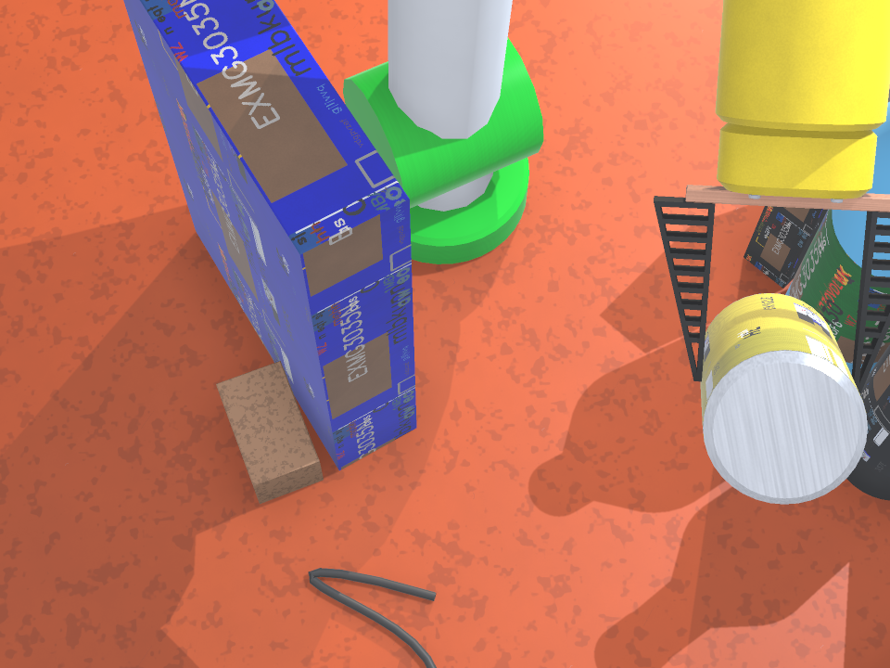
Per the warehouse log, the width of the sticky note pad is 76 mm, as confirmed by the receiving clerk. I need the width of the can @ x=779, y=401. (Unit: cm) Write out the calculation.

Depth ≈ 57.9 cm
Edge pixels: (703, 432), (848, 367)
Size in the image = √((848 − 703)² + (432 − 367)²) = 159 px
Focal length ≈ 1410 px
True size = depth × size in the image ÷ focal length = 57.9 × 159 ÷ 1410 = 6.5 cm
